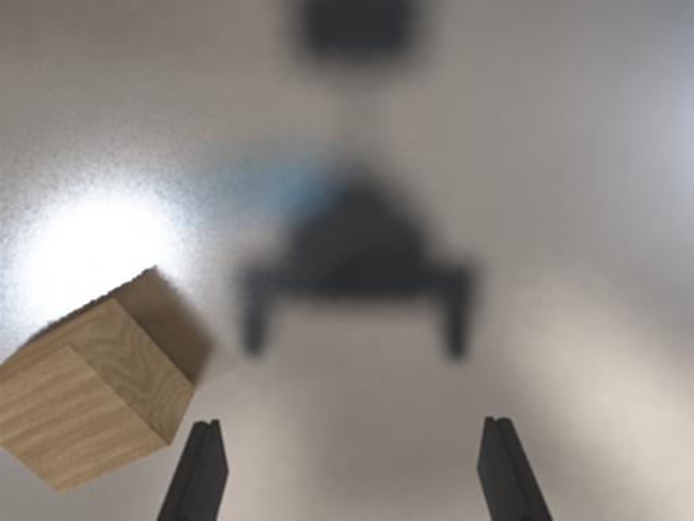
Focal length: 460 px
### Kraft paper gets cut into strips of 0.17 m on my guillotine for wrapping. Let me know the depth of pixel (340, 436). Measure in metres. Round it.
0.17 m.

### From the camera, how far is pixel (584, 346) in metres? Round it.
0.15 m.

